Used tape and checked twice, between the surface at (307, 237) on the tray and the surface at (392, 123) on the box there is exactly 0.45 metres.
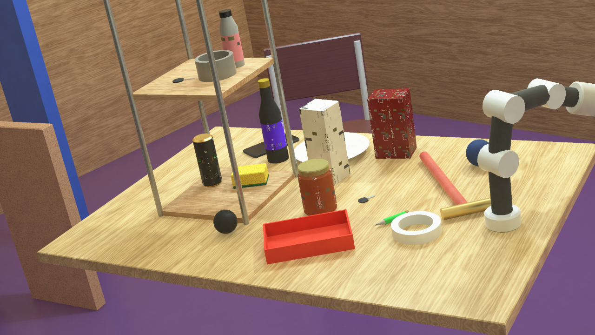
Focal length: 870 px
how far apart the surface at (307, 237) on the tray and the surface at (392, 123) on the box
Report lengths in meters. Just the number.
0.45

